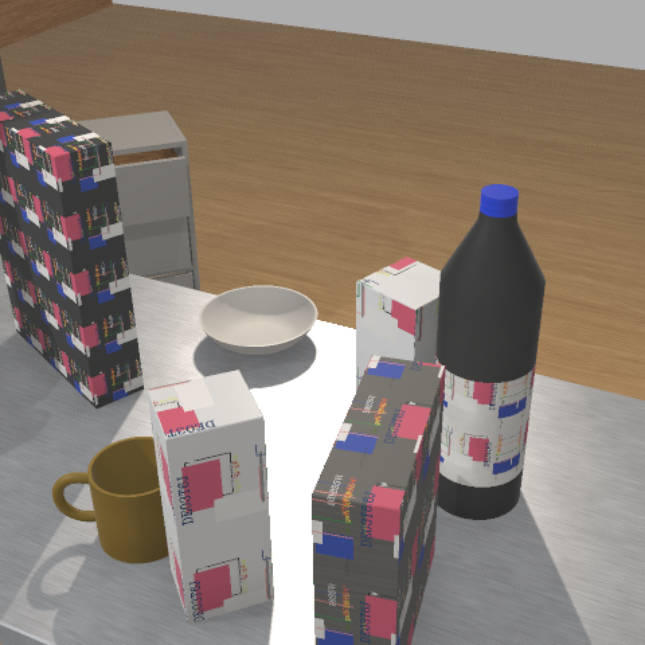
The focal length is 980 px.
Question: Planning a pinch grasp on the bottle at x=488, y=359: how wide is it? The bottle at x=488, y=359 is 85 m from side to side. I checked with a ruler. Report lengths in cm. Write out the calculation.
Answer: 85 m can't be right, so I'll go by the picture.
Depth ≈ 84.1 cm
Endpoints: (436, 349), (536, 354)
Size in the image = √((536 - 436)² + (354 - 349)²) = 100 px
Actual size = depth × size in the image / focal length = 84.1 × 100 / 980 = 8.6 cm
